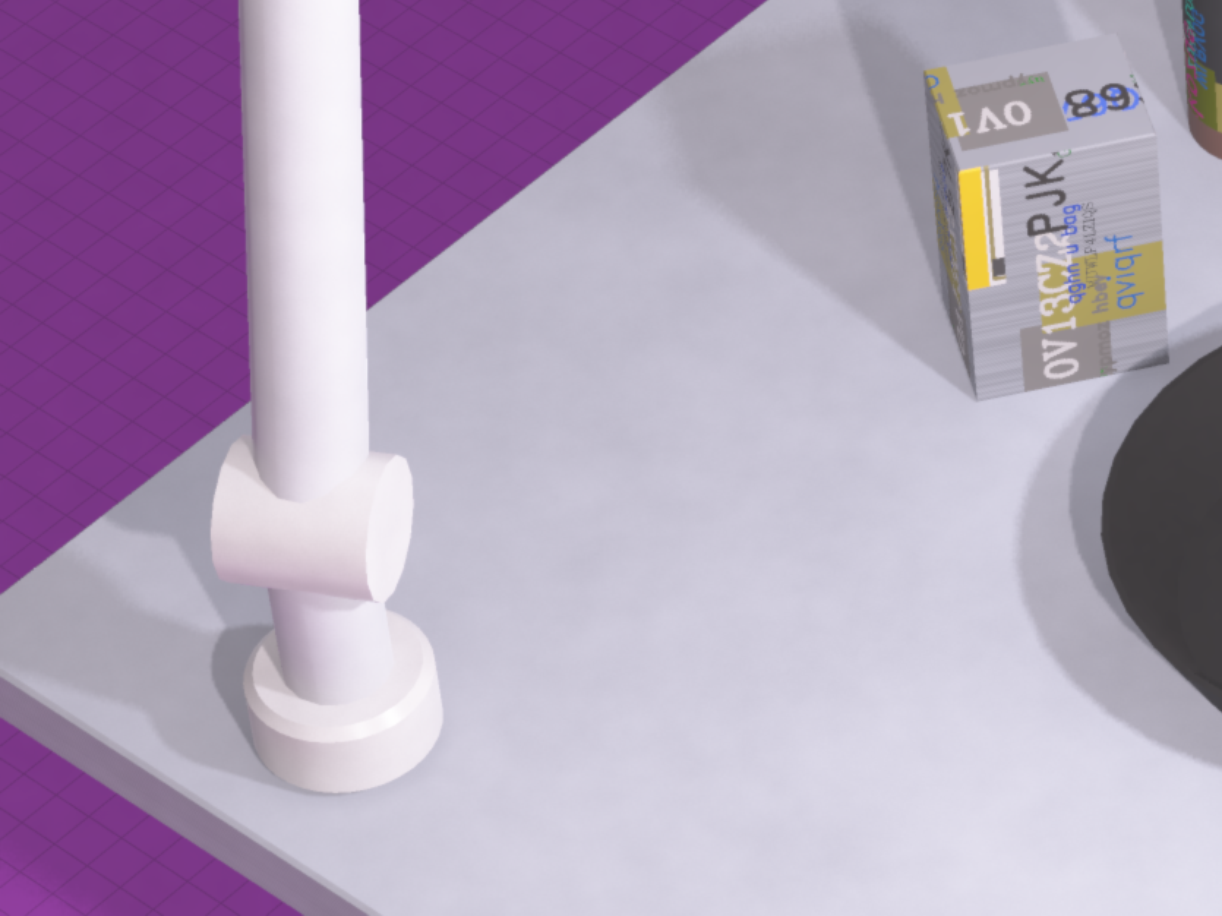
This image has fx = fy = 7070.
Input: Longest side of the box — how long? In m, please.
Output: Maybe 0.13 meters.
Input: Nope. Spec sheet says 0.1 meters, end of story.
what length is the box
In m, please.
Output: According to the information above, 0.1 meters.
